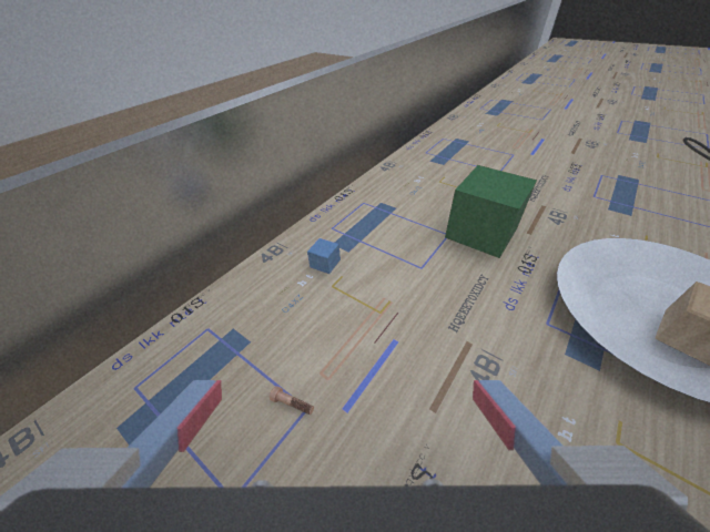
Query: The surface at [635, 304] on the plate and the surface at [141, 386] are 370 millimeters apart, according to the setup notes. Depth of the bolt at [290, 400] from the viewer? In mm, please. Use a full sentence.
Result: Seen from the camera, the bolt at [290, 400] lies at a depth of 197 millimeters.
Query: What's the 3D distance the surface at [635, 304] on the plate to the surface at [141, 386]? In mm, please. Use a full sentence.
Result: Between the surface at [635, 304] on the plate and the surface at [141, 386], the distance is 370 millimeters.
